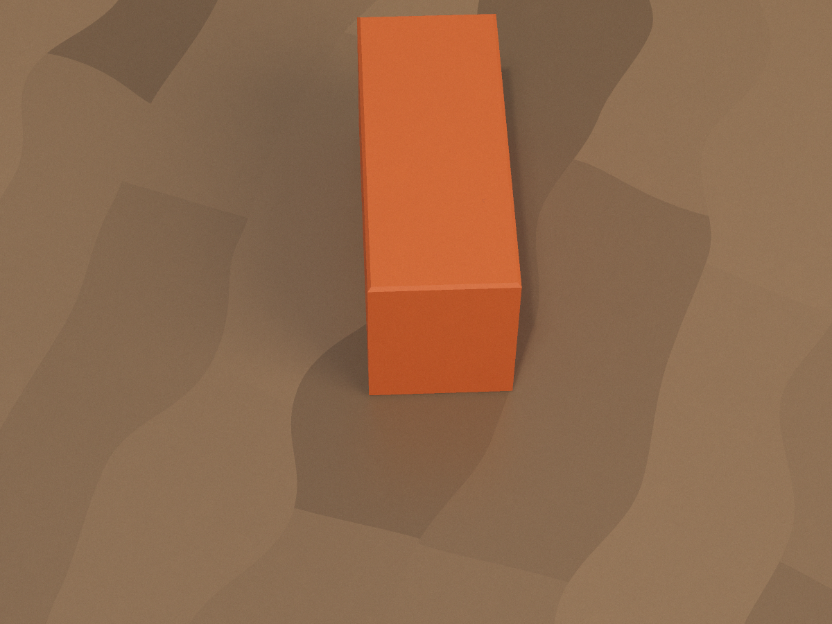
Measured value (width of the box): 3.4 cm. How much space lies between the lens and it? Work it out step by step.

Real size ≈ 3.4 cm (given)
Endpoints: (361, 206), (513, 201)
Size in the image = sqrt((513 - 361)^2 + (206 - 201)^2) = 152 px
Focal length ≈ 2020 px
Distance = focal length * real size / size in the image = 2020 * 3.4 / 152 = 45.2 cm
